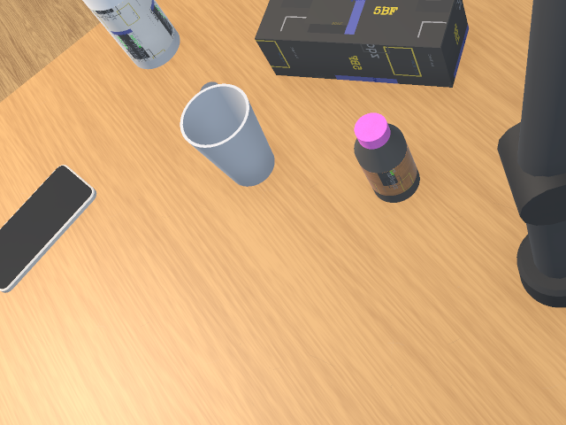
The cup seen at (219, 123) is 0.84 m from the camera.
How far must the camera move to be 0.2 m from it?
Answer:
0.64 m
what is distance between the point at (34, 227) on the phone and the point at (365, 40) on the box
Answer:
0.429 m
